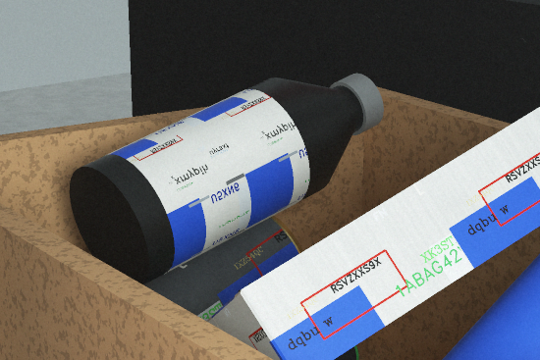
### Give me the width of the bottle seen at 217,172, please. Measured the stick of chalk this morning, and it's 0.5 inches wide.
2.4 inches

